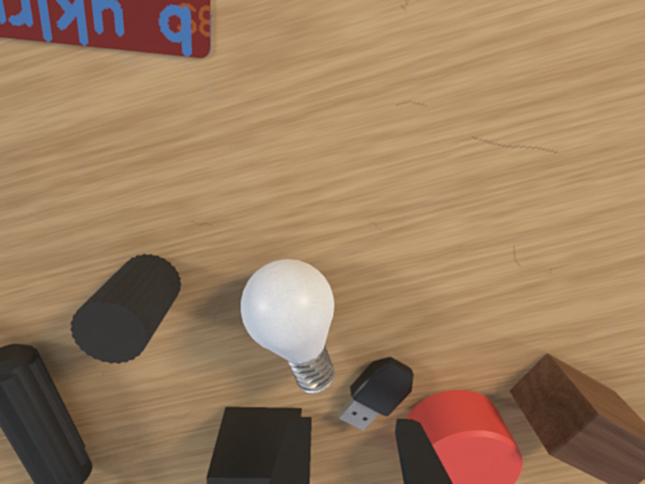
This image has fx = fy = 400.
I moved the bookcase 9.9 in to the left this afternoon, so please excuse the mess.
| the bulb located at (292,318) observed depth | 4.4 in |
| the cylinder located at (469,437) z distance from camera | 5.5 in |
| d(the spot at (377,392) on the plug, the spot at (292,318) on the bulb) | 2.3 in |
